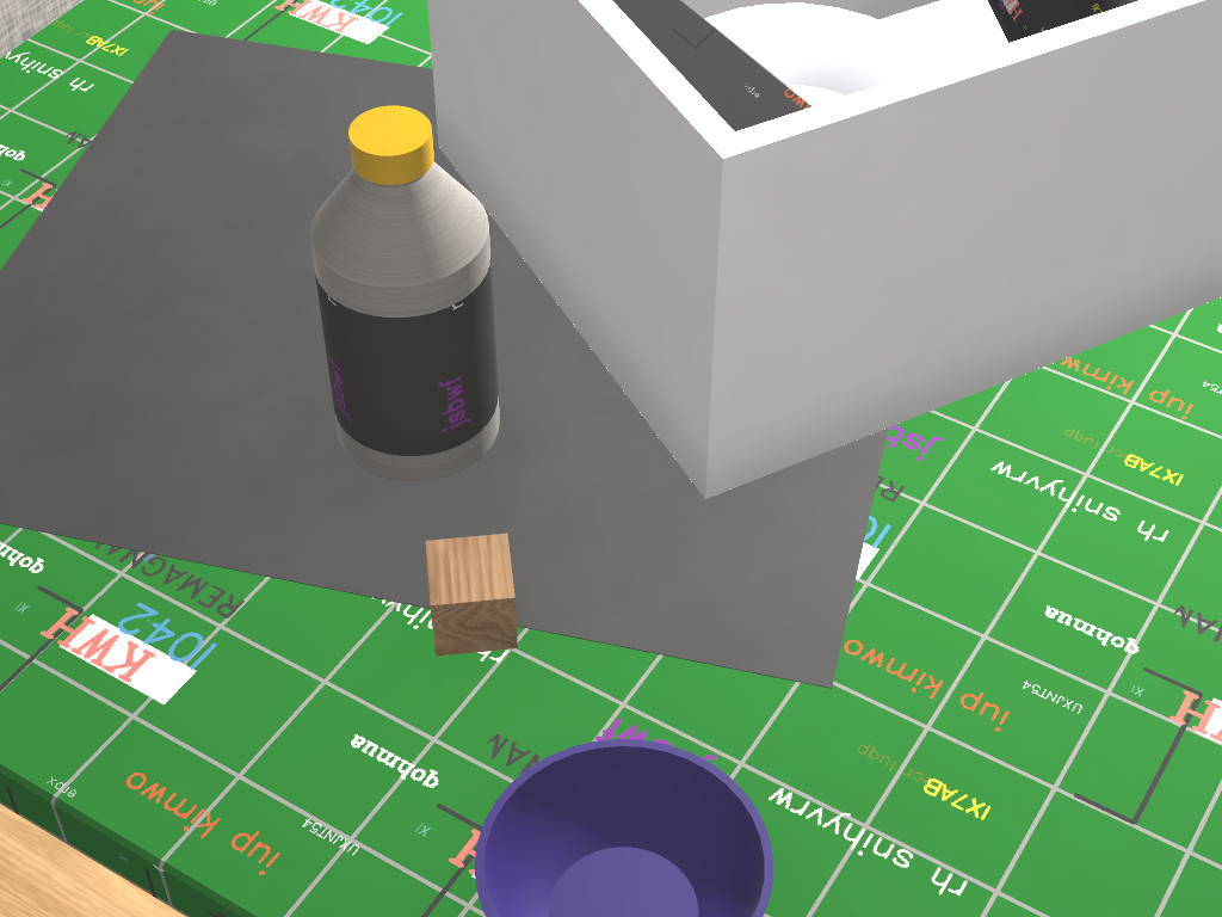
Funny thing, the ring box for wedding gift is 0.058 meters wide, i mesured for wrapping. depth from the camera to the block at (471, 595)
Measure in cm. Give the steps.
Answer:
Physical size ≈ 3.1 cm
Edges: (429, 598), (514, 590)
Size in pixels = √((514 - 429)² + (598 - 590)²) = 85 px
Focal length ≈ 1980 px
Distance from the camera = focal length × physical size / size in pixels = 1980 × 3.1 / 85 = 72.2 cm
